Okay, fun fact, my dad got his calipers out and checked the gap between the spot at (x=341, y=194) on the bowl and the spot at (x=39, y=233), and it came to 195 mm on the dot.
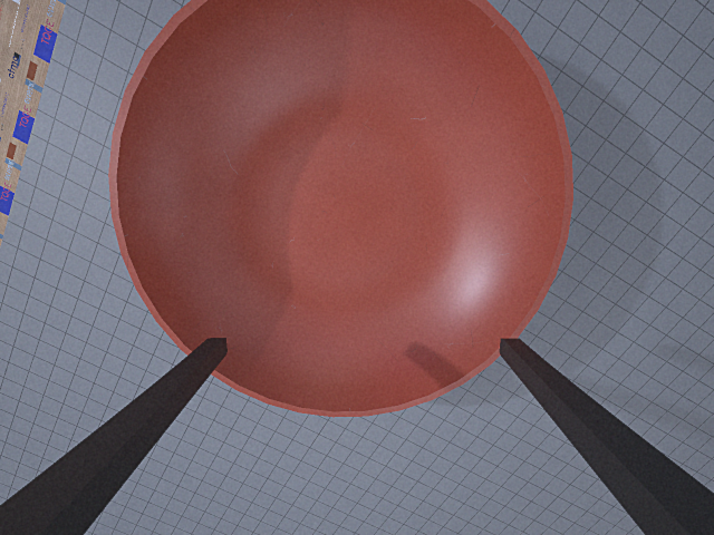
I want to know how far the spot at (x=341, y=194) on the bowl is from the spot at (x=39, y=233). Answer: It's 195 mm.
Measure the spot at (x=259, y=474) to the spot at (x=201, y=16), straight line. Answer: I get 296 mm.
